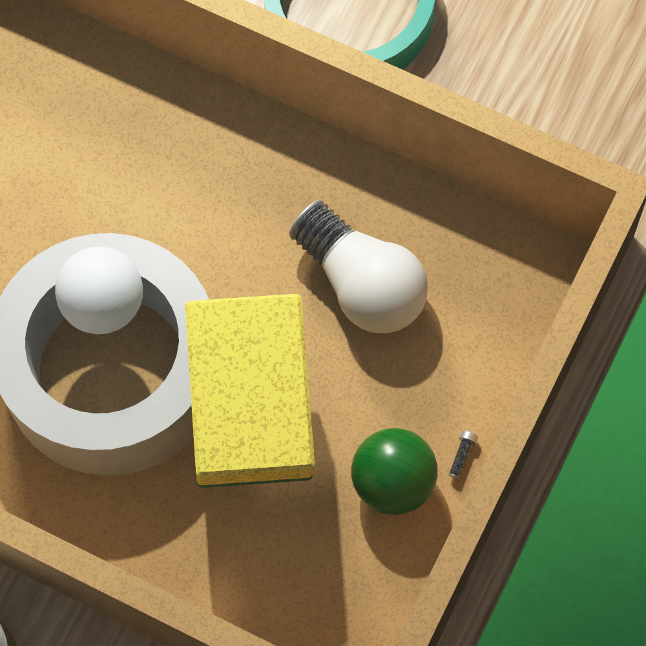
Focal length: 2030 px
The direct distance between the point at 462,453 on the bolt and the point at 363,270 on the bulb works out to 10.4 cm.
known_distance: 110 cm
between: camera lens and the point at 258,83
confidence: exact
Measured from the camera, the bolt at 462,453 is 103.4 cm away.
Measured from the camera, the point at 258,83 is 110 cm away.
